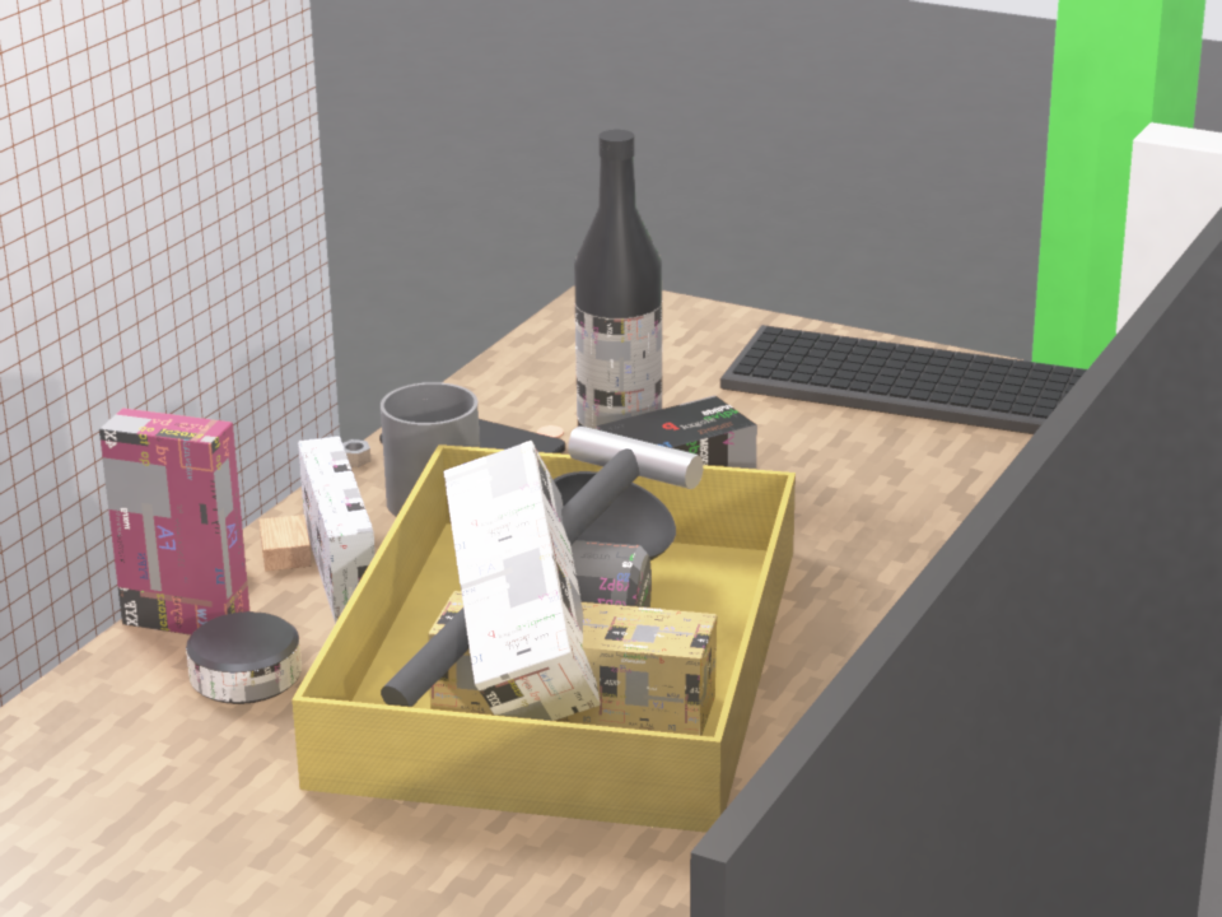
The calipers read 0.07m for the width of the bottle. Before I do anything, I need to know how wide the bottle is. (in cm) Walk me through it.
Real span = 7.0 cm (from the question)
No estimate is needed, so the answer is 7.0 cm.
